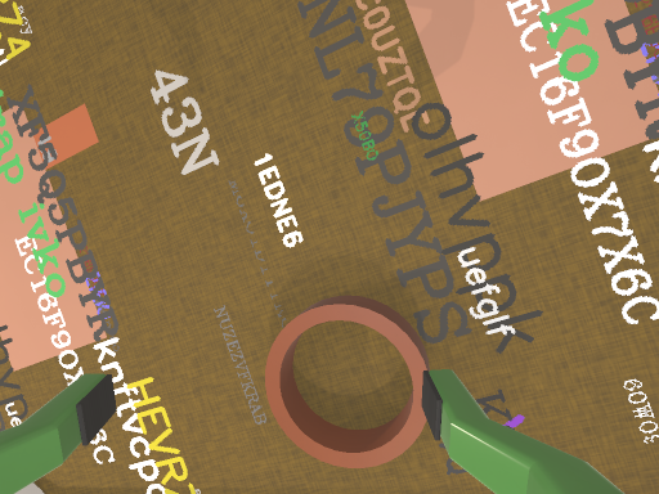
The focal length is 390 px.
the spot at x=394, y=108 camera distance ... 0.222 m
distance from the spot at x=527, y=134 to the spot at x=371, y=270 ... 0.112 m
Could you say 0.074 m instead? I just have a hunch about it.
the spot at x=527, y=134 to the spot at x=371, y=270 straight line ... 0.112 m
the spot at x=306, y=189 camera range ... 0.238 m
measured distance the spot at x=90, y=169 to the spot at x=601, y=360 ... 0.339 m
